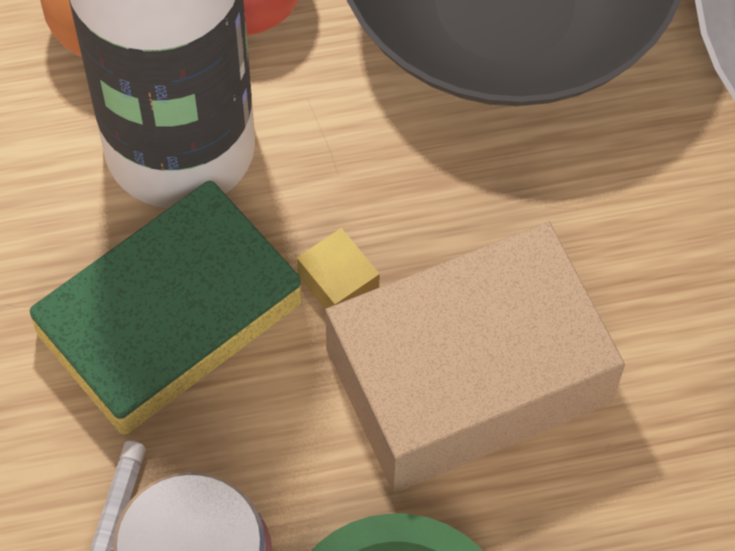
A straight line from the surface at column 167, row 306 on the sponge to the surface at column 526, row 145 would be 20.3 cm long.
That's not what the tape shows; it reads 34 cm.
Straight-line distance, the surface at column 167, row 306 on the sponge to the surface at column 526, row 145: 34 cm.
